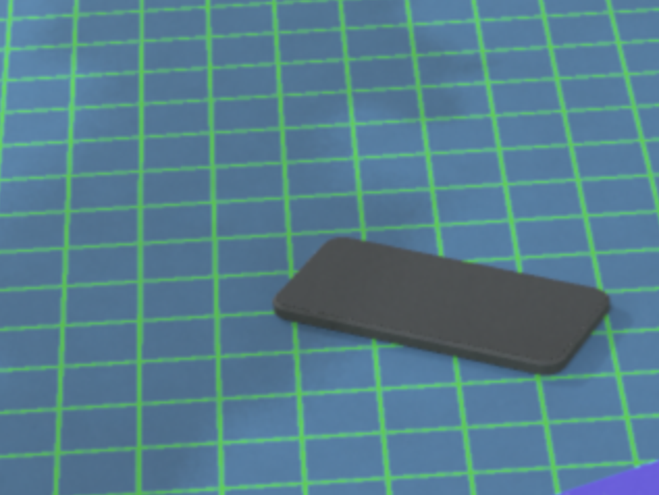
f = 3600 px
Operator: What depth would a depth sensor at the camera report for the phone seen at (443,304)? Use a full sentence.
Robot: The phone seen at (443,304) has a depth from the camera of 5.6 feet.
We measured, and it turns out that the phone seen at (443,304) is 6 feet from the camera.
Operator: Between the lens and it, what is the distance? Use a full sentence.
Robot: The distance between the lens and the phone seen at (443,304) is 6 feet.
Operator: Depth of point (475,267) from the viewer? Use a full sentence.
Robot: Measured from the camera, point (475,267) is 6.1 feet away.
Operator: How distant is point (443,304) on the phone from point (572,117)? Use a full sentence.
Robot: Taking depth into account, point (443,304) on the phone and point (572,117) are 0.7 feet apart.
